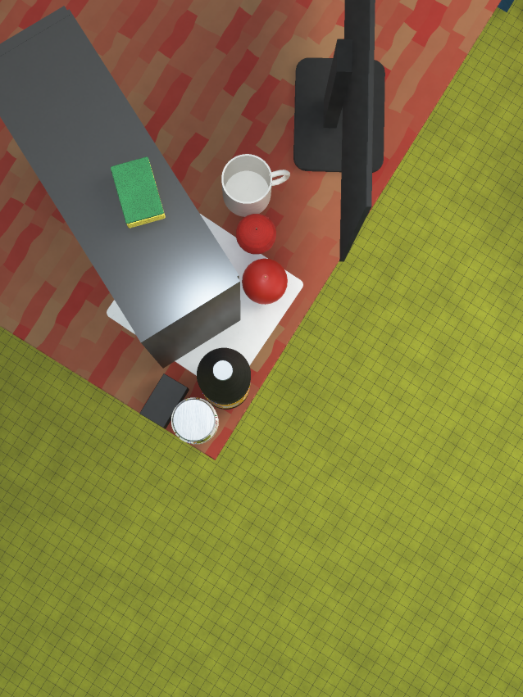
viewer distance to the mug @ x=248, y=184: 1.9 m
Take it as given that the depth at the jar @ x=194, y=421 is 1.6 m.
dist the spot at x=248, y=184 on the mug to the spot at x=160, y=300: 0.5 m
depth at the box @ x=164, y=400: 1.7 m
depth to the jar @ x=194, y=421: 1.6 m
